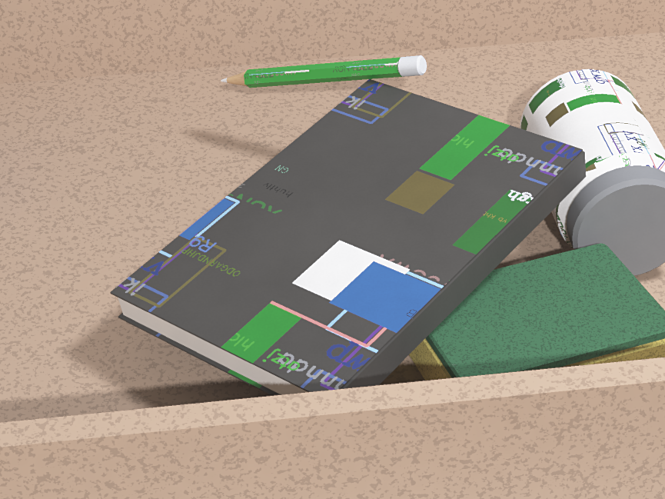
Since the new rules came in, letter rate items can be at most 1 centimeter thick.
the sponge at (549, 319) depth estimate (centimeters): 64
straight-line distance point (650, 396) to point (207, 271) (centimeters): 21
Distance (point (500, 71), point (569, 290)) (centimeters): 25
